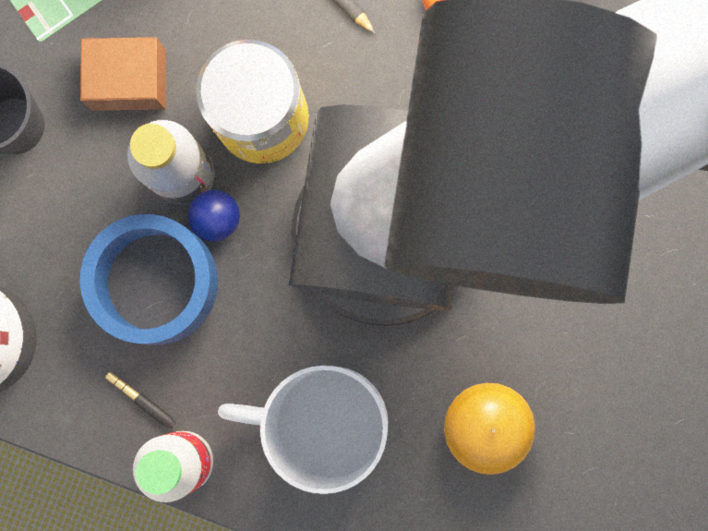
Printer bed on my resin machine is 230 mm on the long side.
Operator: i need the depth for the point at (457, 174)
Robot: 554 mm.
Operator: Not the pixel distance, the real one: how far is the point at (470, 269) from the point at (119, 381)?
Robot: 548 mm.
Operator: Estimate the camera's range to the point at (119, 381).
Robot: 1035 mm.
